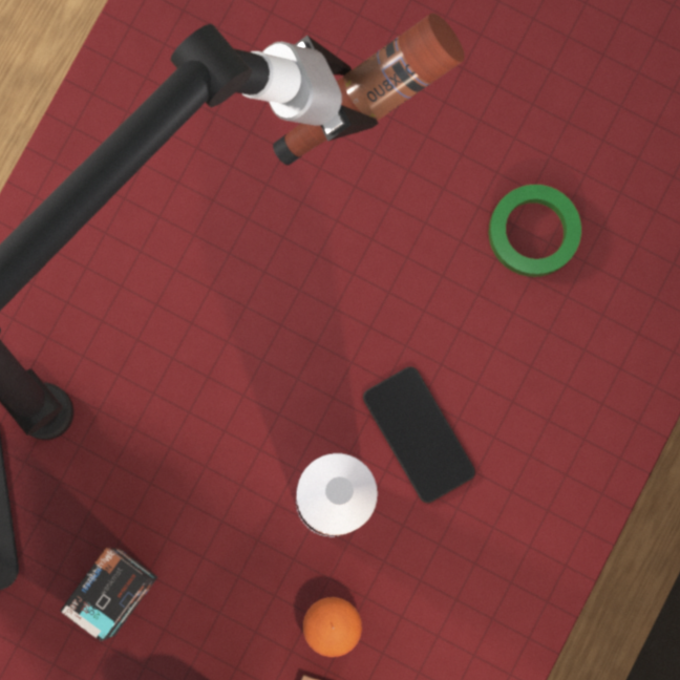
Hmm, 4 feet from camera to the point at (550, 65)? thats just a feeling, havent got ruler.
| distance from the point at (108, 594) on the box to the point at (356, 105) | 2 feet |
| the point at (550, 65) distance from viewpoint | 7 feet |
